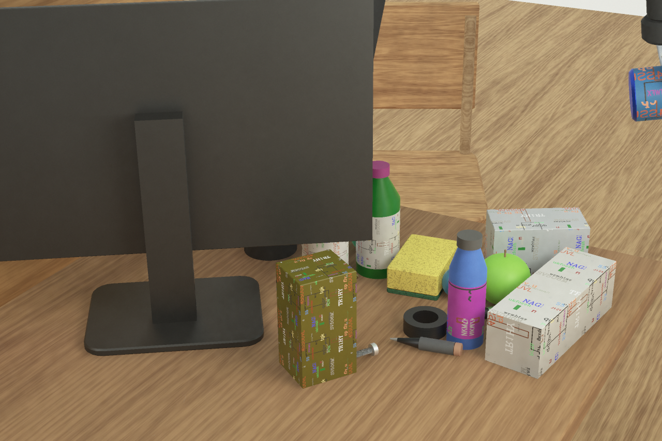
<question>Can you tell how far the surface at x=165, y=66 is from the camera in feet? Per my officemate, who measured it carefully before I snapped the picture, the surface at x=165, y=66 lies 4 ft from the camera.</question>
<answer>4 ft</answer>
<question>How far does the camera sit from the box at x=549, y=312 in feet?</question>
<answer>About 4 ft</answer>
